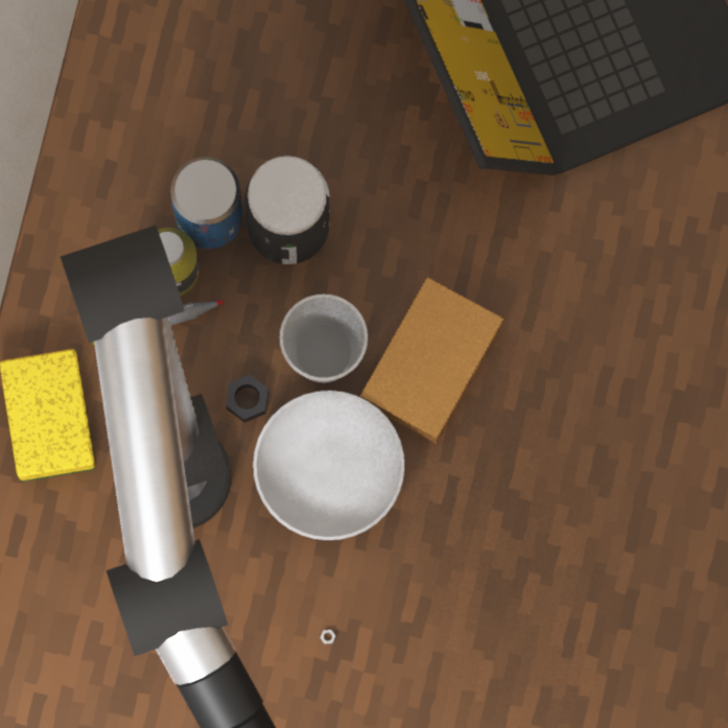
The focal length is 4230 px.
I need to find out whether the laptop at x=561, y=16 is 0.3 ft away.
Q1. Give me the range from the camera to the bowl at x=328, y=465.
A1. The camera sees the bowl at x=328, y=465 at a depth of 13.4 ft.

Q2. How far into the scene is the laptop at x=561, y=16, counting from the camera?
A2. Relative to the camera, the laptop at x=561, y=16 sits at a depth of 13.7 ft.

